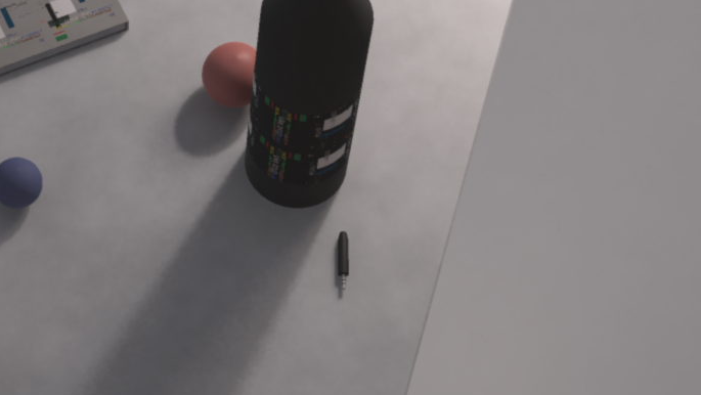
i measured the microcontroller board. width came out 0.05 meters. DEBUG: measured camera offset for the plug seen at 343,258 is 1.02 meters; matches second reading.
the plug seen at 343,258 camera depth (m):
1.02
